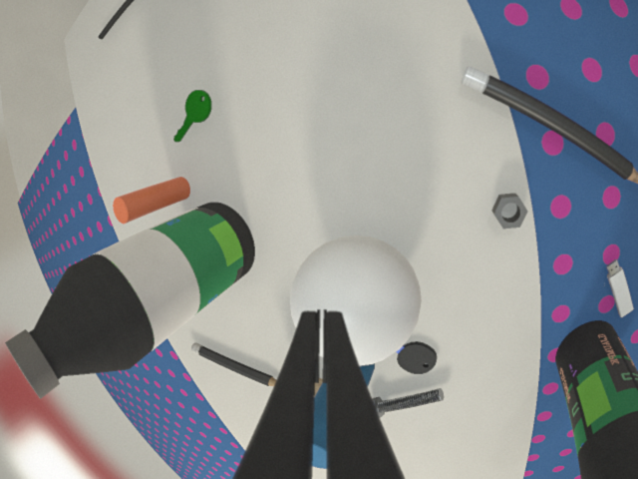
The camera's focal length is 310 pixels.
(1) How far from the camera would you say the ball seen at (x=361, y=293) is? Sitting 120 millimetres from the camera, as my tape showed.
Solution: 120 millimetres
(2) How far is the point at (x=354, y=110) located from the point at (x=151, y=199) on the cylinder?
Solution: 134 millimetres
